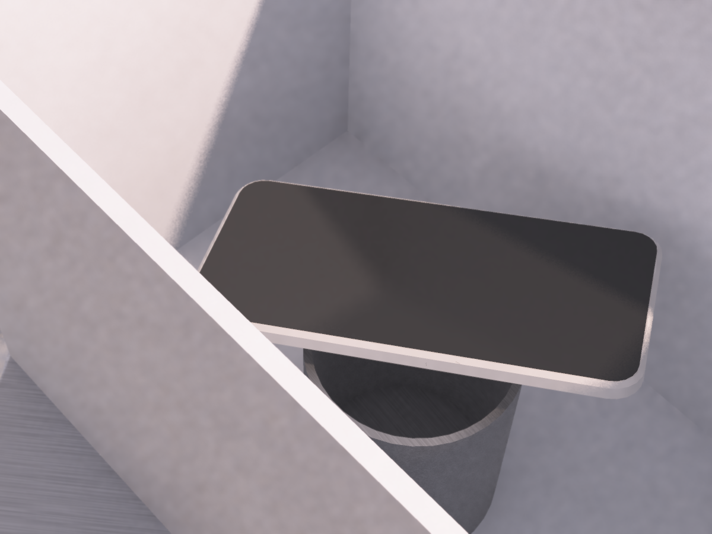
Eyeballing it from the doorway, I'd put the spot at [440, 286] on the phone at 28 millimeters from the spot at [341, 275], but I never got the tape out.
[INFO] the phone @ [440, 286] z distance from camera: 471 millimeters
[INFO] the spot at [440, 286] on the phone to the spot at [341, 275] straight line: 35 millimeters
